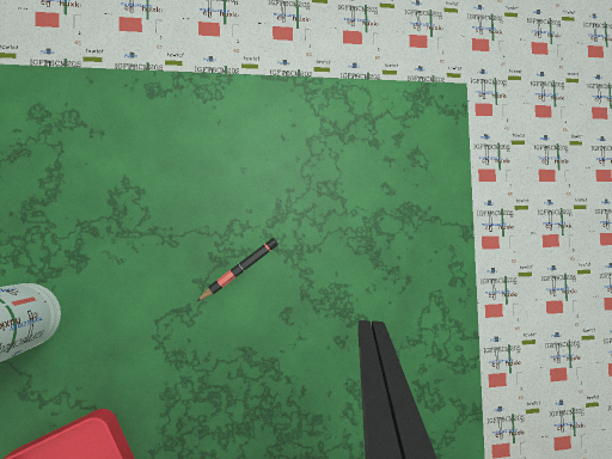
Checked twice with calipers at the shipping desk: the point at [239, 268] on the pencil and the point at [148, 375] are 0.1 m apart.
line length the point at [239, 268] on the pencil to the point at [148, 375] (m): 0.1
